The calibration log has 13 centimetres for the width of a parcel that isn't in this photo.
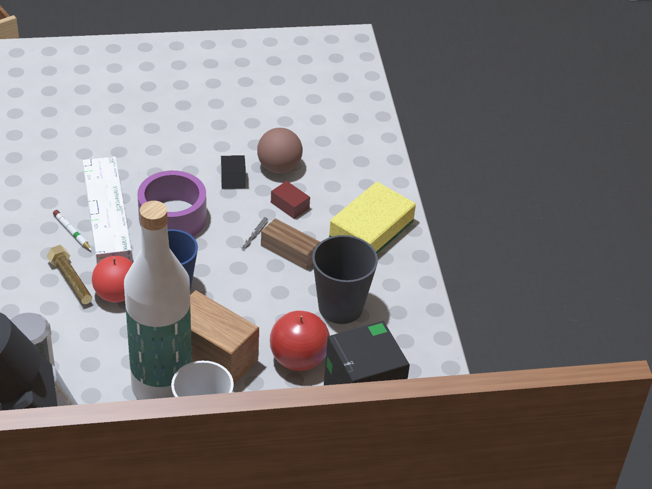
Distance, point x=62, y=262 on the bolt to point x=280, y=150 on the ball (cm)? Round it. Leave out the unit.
35
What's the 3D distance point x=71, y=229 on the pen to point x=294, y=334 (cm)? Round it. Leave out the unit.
39
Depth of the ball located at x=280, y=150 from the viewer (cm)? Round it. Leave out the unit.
196
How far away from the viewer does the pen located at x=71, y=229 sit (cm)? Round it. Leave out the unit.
189
